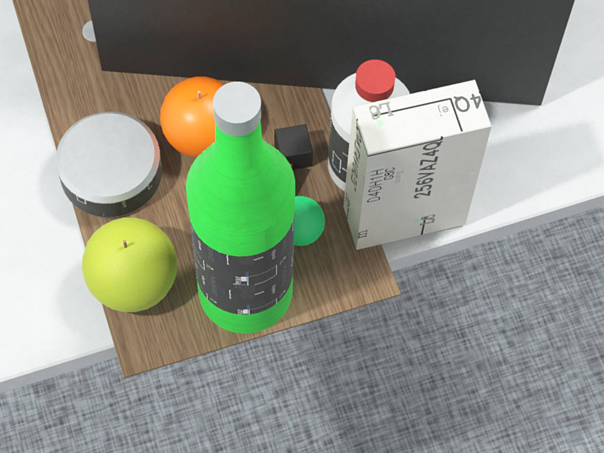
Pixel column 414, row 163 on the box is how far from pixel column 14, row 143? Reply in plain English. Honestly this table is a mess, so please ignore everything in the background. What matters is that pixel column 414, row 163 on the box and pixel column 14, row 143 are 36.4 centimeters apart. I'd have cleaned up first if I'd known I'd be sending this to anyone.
36.4 centimeters
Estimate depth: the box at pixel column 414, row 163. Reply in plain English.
It's 111 centimeters away.
